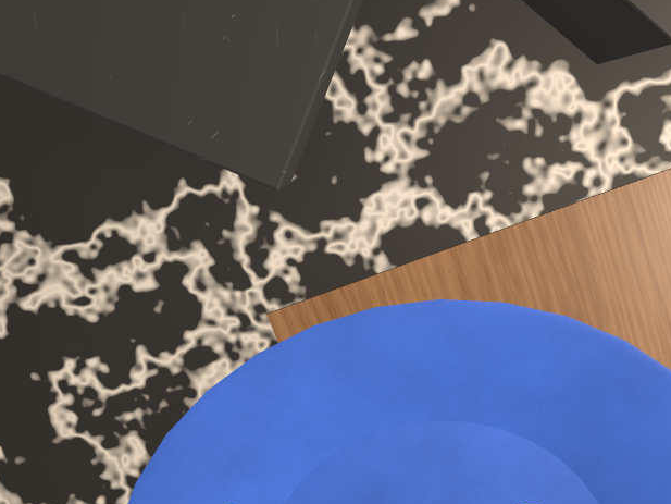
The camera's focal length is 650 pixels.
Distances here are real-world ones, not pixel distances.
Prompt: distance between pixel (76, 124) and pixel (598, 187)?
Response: 18.1 centimetres

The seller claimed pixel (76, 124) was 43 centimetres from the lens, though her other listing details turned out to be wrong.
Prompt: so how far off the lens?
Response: 22.8 centimetres

